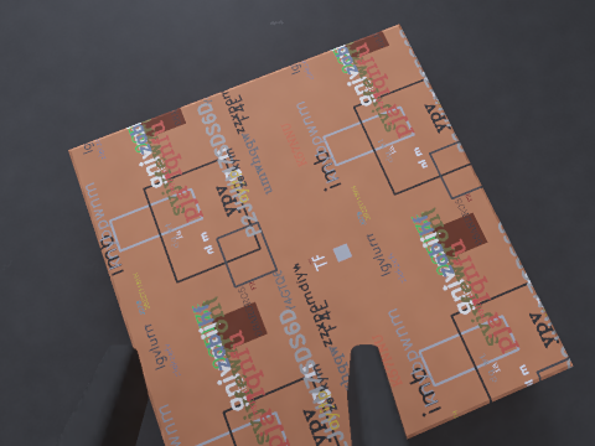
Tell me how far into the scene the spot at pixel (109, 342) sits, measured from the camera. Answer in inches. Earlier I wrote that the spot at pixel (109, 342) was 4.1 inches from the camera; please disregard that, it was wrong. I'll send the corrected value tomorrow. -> Roughly 5.4 inches
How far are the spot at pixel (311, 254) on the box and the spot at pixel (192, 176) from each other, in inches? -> Roughly 1.3 inches
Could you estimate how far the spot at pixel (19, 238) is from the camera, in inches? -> Roughly 5.6 inches
